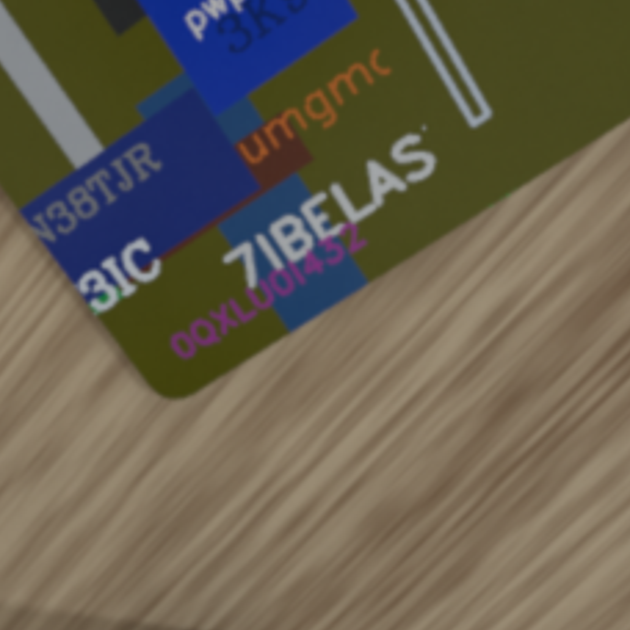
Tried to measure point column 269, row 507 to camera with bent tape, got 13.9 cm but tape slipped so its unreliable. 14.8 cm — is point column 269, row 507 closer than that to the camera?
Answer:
Yes
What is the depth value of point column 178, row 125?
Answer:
~9.7 cm
